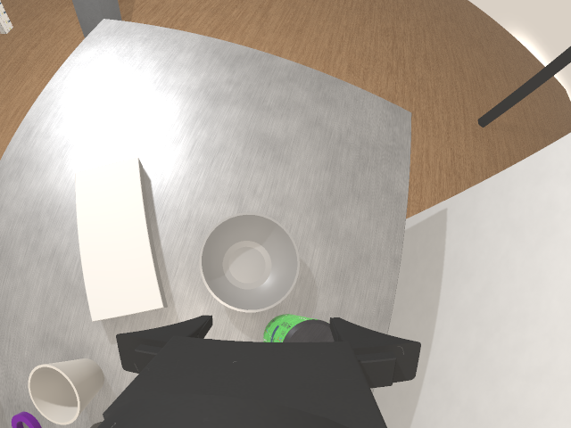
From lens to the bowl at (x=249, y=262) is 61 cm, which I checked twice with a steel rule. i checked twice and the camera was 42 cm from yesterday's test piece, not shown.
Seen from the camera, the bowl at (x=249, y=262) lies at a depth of 61 cm.
